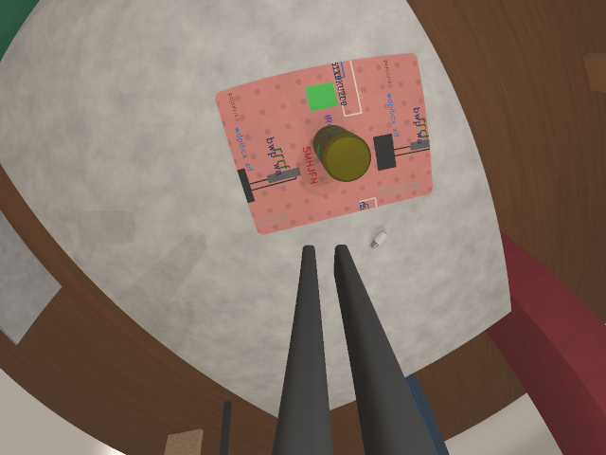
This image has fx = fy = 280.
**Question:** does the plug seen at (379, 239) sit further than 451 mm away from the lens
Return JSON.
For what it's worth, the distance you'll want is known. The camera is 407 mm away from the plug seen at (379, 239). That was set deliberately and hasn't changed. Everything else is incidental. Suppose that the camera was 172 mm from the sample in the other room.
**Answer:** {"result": false}

